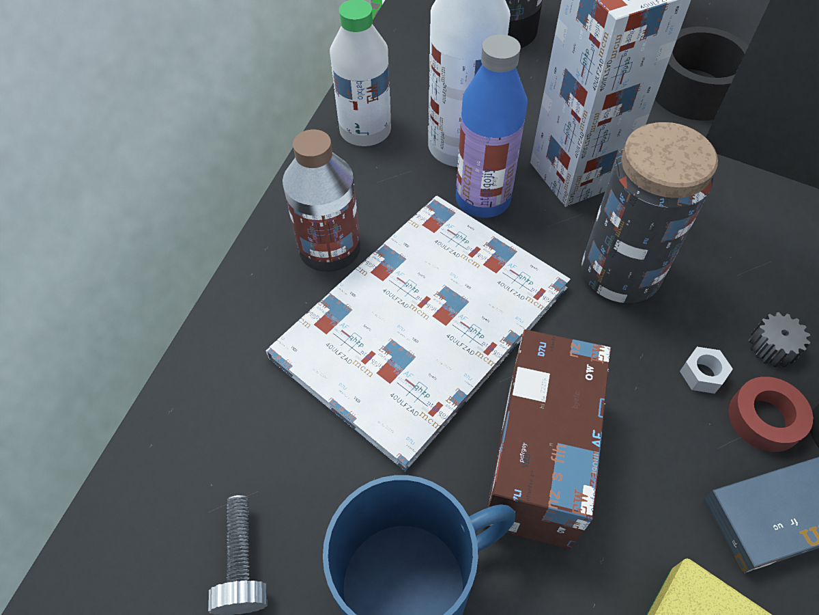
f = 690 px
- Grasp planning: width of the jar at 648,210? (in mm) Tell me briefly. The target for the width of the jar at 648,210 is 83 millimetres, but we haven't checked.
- For the jar at 648,210, the width is 70 millimeters.
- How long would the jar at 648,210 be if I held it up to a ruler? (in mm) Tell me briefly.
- The longest visible dimension of the jar at 648,210 is 158 millimeters.
